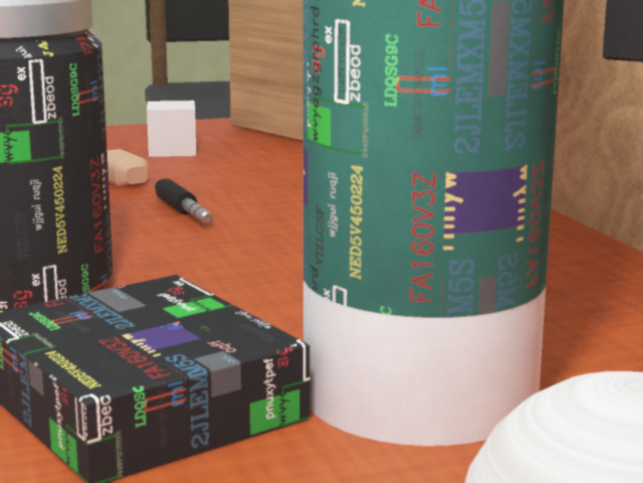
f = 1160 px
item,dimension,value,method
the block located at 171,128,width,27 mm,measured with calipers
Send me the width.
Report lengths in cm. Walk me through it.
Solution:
Real span ≈ 2.7 cm (your figure)
There's nothing to calculate: the width is 2.7 cm.
